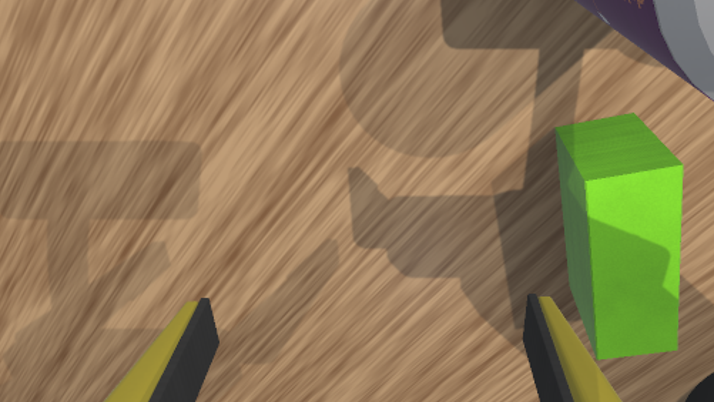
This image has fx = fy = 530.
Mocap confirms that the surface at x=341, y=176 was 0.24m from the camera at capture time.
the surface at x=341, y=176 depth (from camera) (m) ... 0.24
